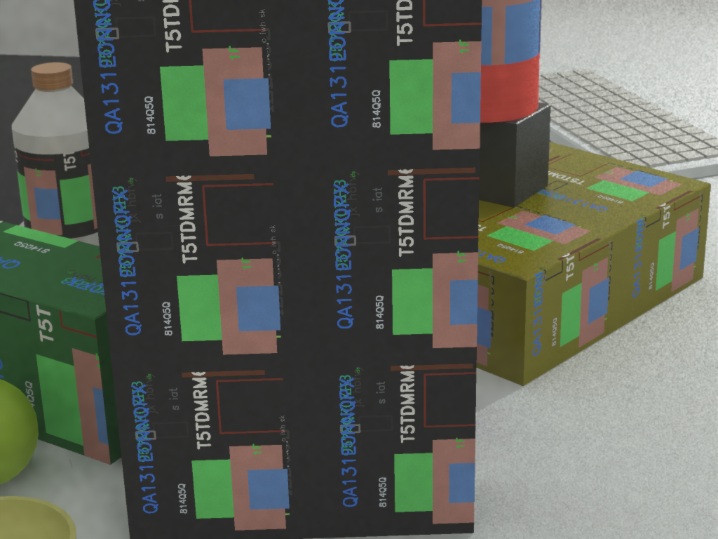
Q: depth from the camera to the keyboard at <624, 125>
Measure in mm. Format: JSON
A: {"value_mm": 1325}
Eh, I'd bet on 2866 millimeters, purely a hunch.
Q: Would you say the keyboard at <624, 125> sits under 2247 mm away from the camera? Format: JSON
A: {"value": true}
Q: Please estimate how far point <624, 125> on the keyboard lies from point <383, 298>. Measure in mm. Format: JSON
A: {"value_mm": 682}
